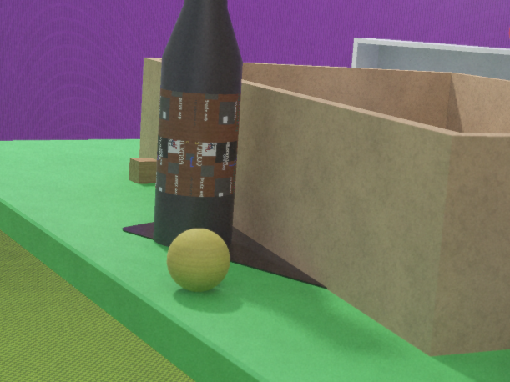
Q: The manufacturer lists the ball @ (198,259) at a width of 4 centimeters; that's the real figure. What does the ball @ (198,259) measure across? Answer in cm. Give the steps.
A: Actual span = 4.0 cm (from the question)
So the width is 4.0 cm.
